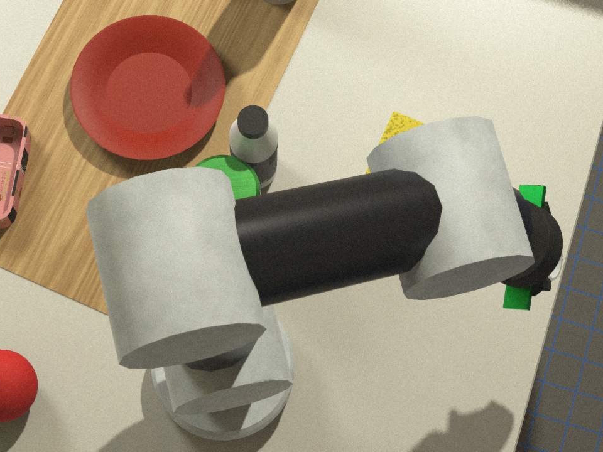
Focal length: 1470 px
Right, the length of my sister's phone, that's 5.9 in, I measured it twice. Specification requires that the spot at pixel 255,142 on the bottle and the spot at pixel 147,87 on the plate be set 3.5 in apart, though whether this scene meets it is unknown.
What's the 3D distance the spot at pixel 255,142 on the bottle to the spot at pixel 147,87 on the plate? 7.7 in
